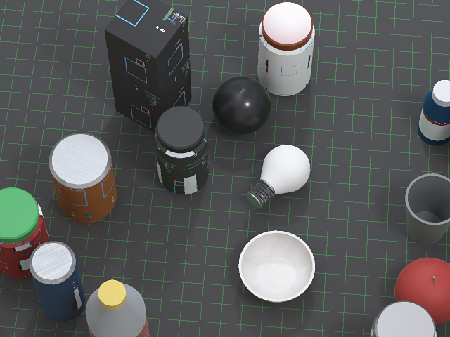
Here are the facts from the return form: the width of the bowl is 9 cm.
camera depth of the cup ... 191 cm
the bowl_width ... 9 cm
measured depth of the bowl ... 188 cm
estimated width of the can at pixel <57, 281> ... 5 cm
